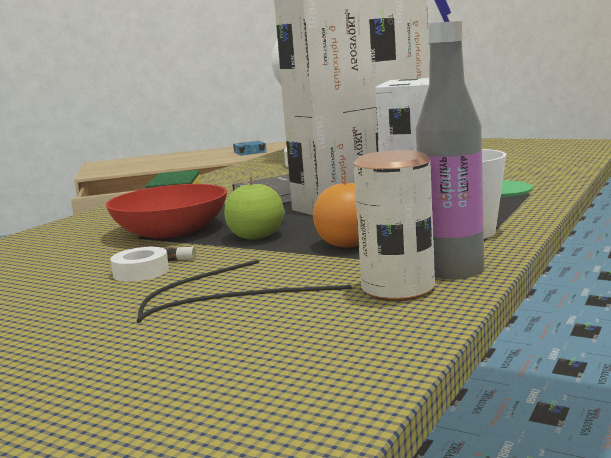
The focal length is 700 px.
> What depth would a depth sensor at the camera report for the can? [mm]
584 millimetres
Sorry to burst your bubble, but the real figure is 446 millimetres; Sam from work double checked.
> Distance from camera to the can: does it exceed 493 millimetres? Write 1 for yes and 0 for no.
0
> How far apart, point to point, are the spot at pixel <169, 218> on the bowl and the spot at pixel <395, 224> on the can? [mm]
254 millimetres
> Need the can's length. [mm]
98 millimetres
